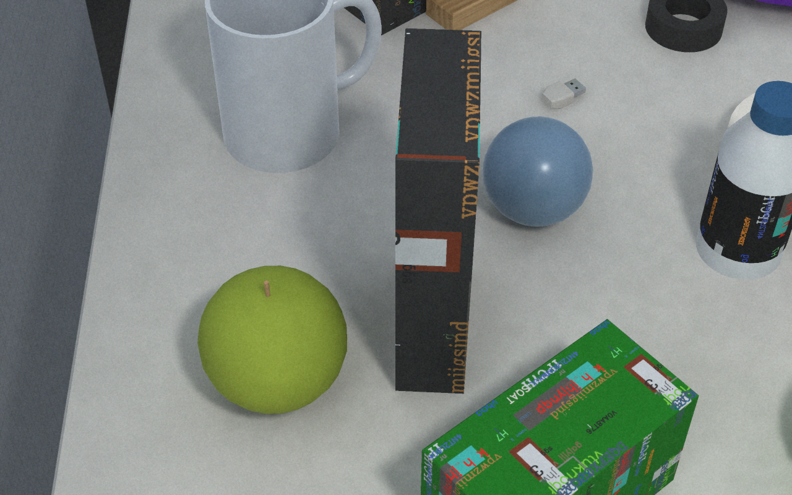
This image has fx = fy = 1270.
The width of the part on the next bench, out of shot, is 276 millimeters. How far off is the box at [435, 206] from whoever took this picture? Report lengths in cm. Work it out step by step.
Actual span: about 3.8 cm
Endpoints: (395, 210), (476, 211)
Apparent span = sqrt((476 - 395)^2 + (211 - 210)^2) = 81 px
Depth = focal length * actual span / apparent span = 1270 * 3.8 / 81 = 59.6 cm
